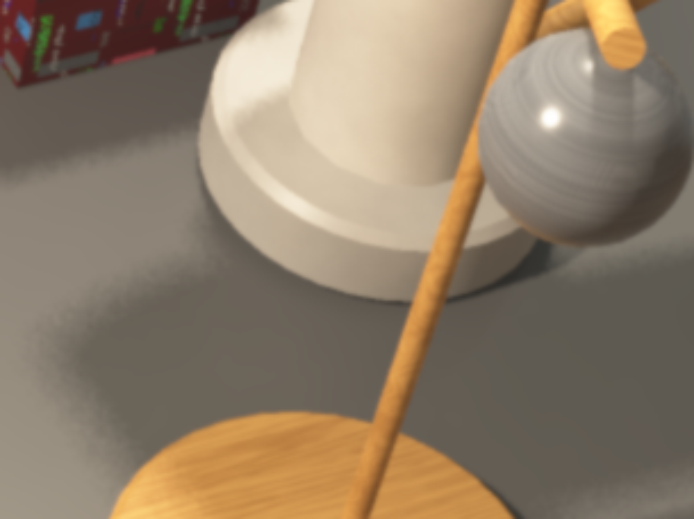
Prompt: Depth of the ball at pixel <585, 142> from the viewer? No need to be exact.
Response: 98 centimeters.

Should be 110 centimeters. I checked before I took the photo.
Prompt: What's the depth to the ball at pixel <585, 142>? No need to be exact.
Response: 110 centimeters.

